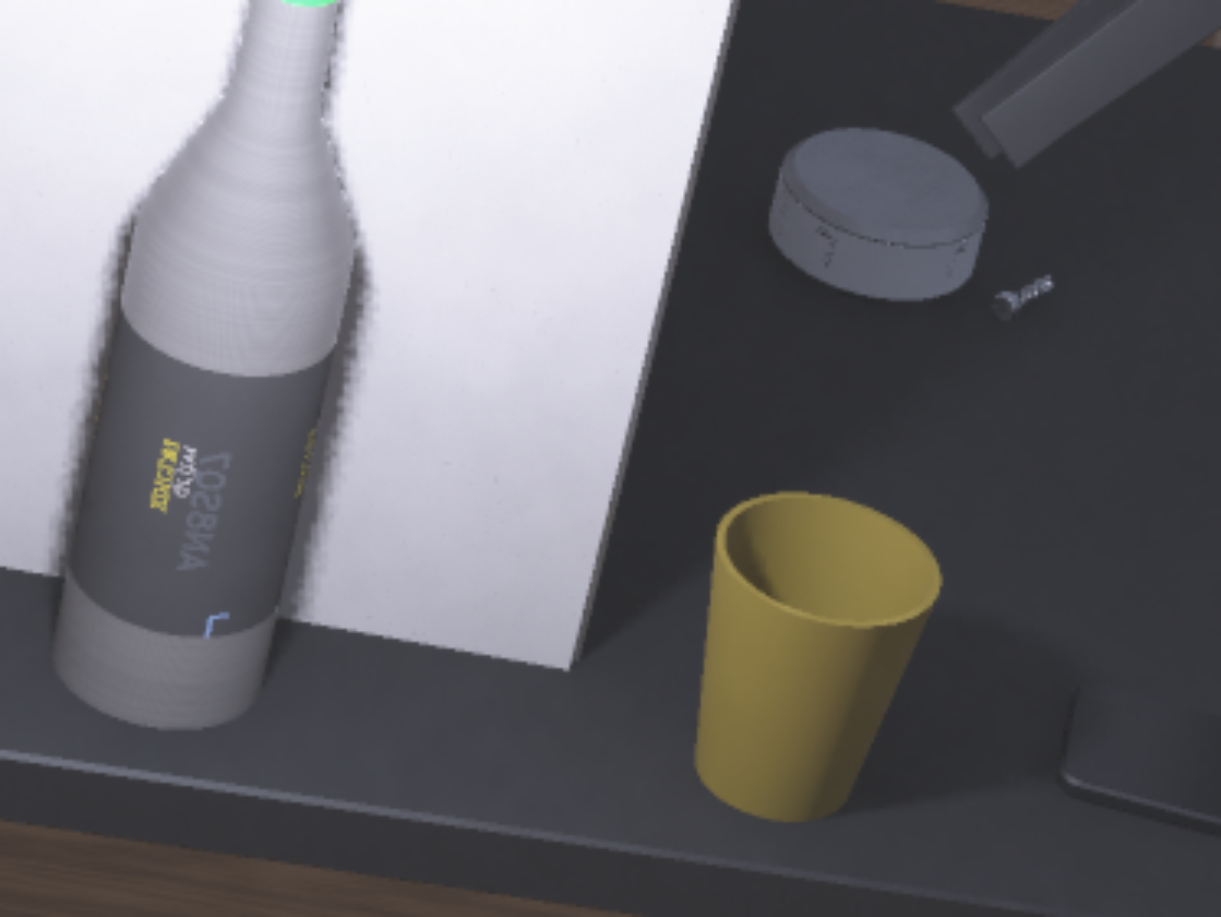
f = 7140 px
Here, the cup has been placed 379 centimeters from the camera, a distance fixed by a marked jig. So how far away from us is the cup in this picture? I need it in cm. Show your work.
Distance ~ 379.0 cm (your figure)
Answer: 379.0 cm
